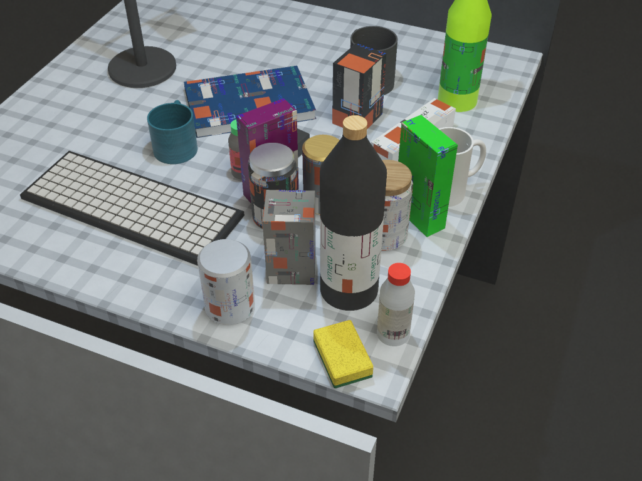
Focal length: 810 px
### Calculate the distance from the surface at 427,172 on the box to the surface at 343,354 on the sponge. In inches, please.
12.2 in.

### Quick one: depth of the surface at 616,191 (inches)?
96.6 in.

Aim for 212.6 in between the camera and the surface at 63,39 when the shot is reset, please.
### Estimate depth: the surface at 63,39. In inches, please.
120.5 in.

